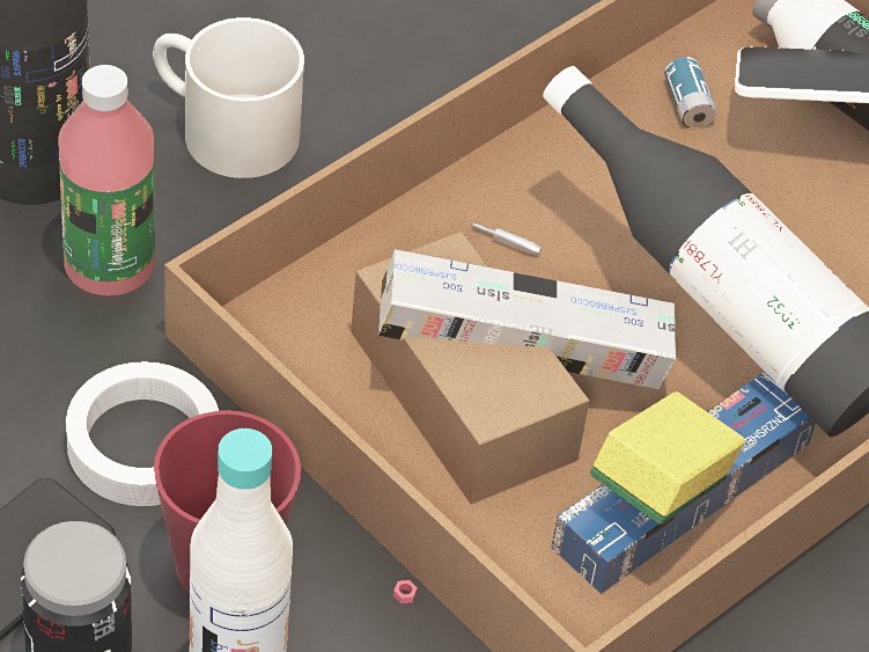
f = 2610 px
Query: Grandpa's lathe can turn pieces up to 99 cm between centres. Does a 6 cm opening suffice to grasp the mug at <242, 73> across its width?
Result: No
